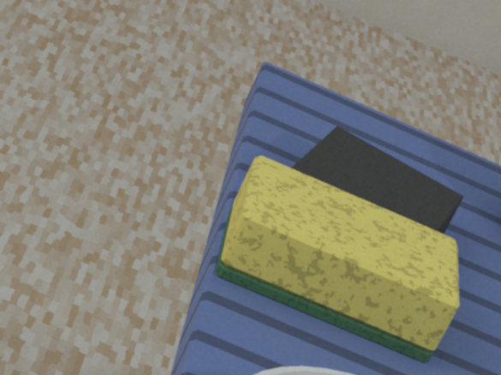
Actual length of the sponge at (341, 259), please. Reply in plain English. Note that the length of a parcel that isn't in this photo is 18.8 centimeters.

I'd put the sponge at (341, 259) at 11.2 centimeters.

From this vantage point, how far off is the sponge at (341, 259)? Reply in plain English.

That's 80.3 centimeters.

